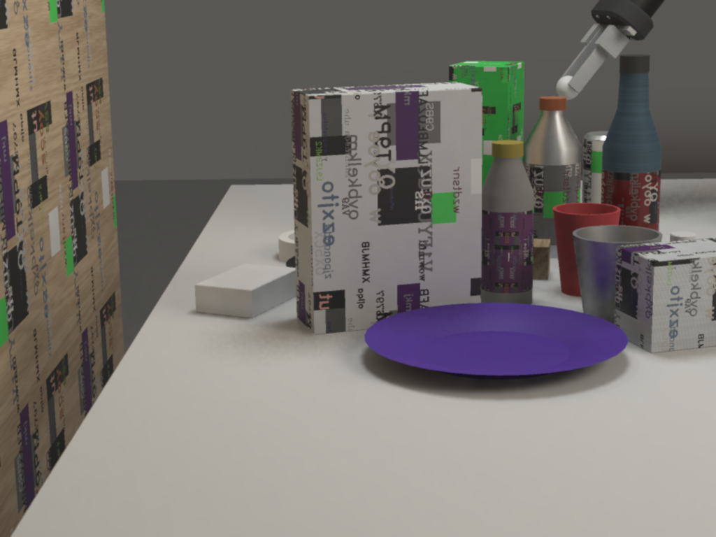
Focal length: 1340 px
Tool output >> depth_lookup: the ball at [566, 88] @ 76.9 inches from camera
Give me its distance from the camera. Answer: The camera is 76.9 inches from the ball at [566, 88].
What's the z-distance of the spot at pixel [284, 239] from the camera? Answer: That's 70.1 inches.
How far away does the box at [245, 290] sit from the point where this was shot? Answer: 58.8 inches from the camera.
